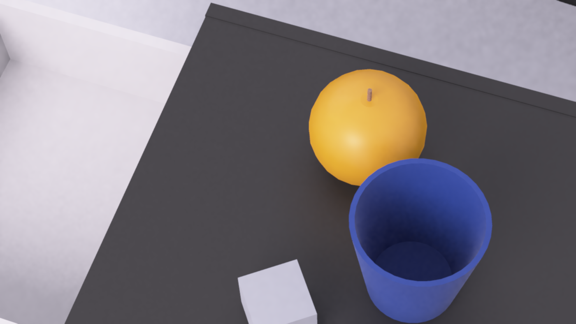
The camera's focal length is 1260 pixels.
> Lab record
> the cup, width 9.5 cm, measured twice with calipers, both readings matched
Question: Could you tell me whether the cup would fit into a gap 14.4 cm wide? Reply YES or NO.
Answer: YES

